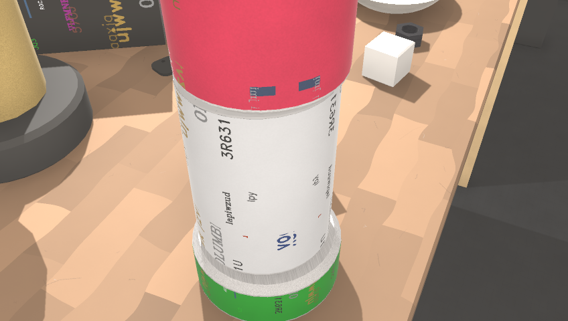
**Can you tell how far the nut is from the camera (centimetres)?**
52.7

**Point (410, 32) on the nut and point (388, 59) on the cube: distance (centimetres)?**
9.3

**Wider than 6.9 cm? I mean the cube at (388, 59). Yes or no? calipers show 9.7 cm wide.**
Yes

